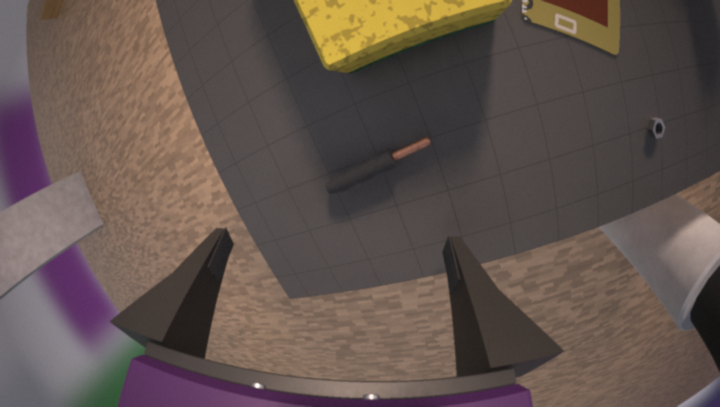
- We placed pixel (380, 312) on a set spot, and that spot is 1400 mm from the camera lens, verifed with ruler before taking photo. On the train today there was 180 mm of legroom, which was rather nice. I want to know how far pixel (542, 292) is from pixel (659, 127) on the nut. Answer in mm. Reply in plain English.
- It comes to 1353 mm.
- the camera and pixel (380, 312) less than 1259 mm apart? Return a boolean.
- False
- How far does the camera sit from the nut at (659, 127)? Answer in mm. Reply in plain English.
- That's 92 mm.
